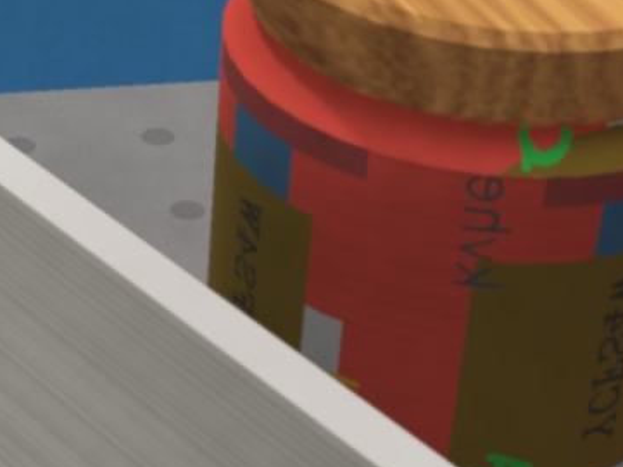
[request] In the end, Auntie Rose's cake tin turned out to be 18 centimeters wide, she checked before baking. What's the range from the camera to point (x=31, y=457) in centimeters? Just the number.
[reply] 33.5
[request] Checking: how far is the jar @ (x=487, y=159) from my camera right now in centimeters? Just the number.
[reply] 29
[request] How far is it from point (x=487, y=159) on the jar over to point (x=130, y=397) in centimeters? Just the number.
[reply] 6.3
